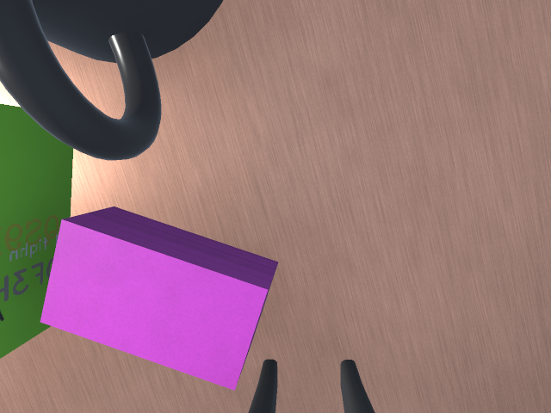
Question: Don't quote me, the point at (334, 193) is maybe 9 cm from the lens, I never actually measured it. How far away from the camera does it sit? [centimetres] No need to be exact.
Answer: about 12 cm

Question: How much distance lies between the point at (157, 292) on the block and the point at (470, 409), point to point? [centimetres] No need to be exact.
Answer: about 12 cm

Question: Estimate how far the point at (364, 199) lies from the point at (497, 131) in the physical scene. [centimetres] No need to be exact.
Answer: about 5 cm

